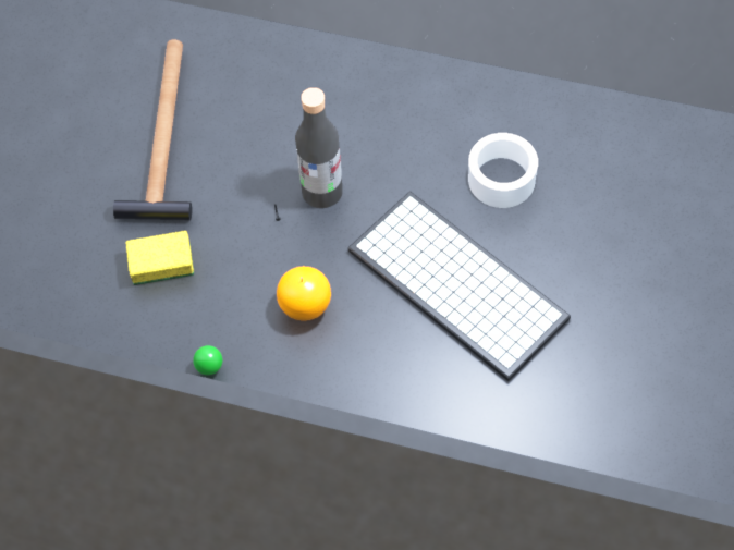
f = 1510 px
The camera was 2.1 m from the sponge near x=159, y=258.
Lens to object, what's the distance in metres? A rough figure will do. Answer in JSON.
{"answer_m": 2.1}
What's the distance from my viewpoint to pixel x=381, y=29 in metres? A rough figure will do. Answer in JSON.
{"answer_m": 3.4}
